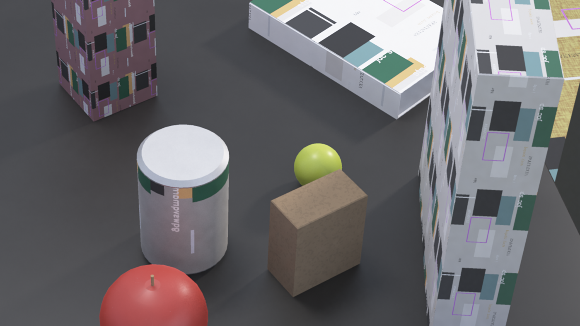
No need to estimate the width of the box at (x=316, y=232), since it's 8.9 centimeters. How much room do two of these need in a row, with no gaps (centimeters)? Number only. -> 17.8
